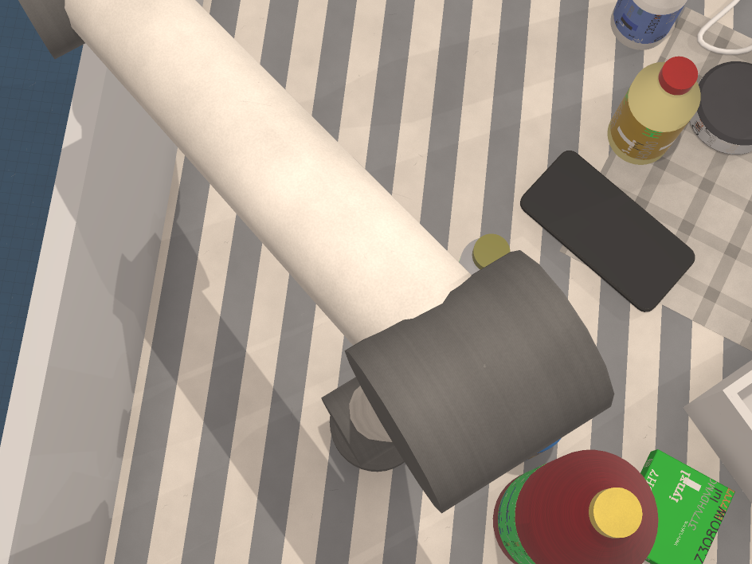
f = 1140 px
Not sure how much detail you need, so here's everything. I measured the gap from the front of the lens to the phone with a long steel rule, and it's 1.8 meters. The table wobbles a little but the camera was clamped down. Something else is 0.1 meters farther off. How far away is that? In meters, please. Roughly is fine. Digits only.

1.9

